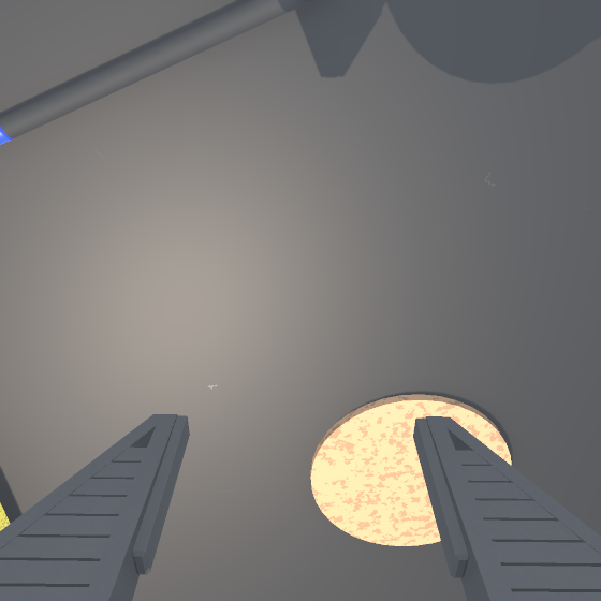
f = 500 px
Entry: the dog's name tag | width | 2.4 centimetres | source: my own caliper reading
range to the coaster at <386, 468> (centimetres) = 23
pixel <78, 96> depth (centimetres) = 15.7
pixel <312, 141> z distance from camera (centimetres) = 16.9
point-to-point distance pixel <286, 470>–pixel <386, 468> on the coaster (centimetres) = 4.7
